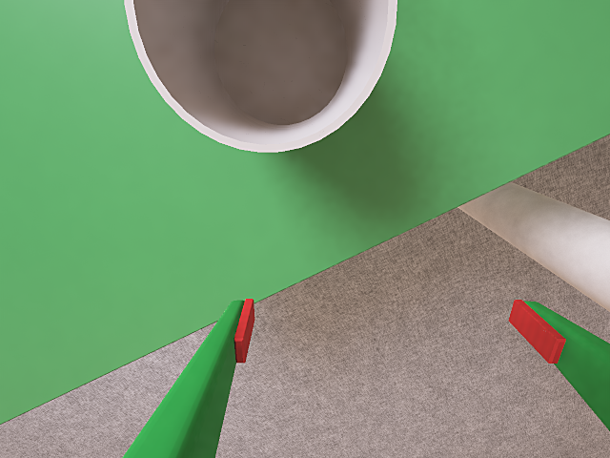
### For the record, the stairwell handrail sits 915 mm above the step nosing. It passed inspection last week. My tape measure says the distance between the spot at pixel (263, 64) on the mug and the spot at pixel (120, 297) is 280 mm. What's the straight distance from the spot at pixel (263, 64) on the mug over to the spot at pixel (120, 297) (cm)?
28 cm.

